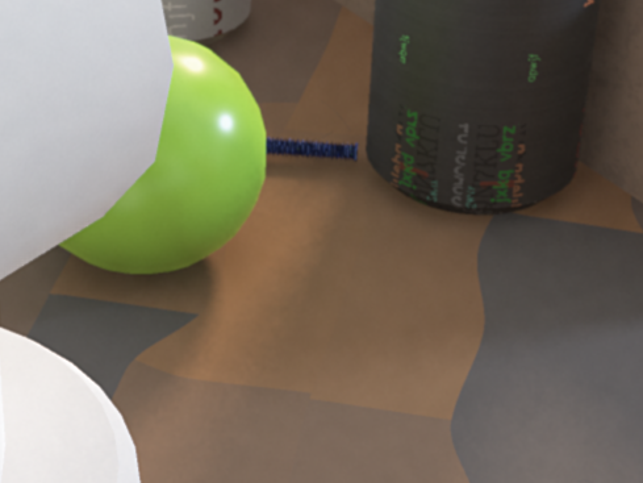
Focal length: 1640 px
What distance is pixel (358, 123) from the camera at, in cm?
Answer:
Close to 52.2 centimeters.
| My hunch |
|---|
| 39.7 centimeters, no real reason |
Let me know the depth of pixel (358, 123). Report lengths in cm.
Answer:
52.2 centimeters or so.
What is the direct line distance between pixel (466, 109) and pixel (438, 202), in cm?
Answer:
~3.1 centimeters
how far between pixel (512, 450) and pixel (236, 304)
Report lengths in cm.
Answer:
About 8.8 centimeters.
